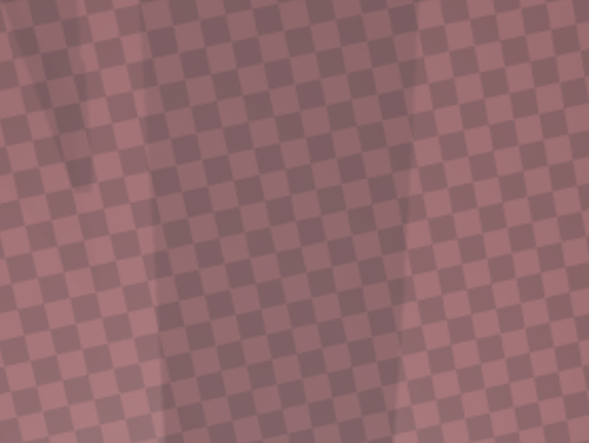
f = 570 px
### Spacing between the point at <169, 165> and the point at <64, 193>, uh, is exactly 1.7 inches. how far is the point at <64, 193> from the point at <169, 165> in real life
1.7 inches.

